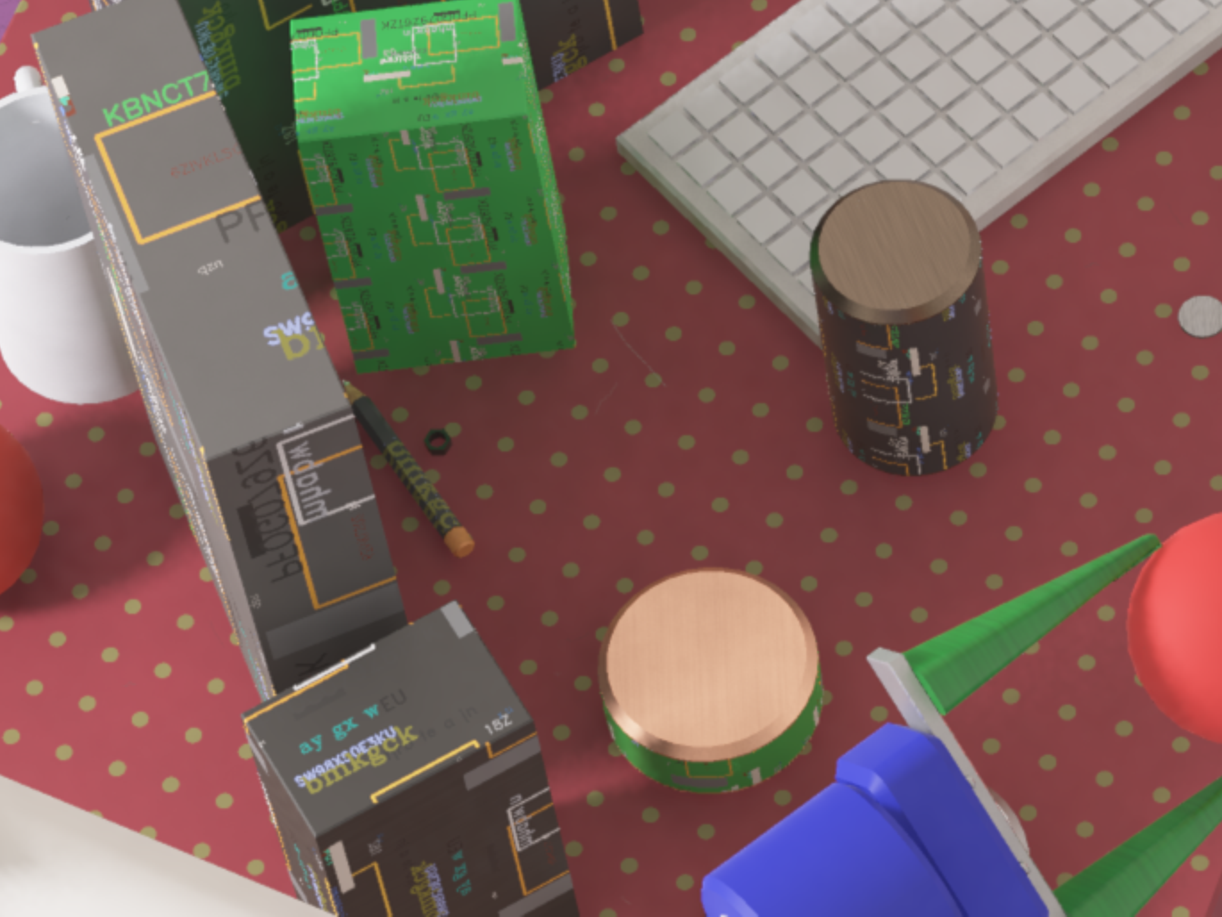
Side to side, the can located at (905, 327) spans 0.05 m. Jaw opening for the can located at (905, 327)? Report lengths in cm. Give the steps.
Physical size = 5.0 cm (given)
Answer: 5.0 cm
